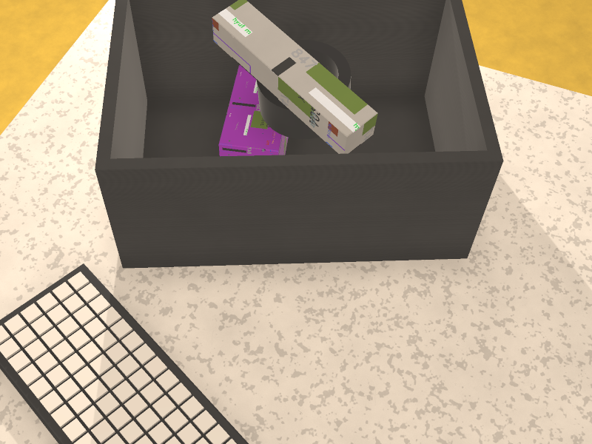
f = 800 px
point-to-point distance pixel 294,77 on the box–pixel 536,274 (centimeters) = 34.4
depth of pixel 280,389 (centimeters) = 79.4
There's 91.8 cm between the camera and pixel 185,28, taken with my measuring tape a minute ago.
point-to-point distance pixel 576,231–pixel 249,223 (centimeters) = 38.1
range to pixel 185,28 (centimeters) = 91.8
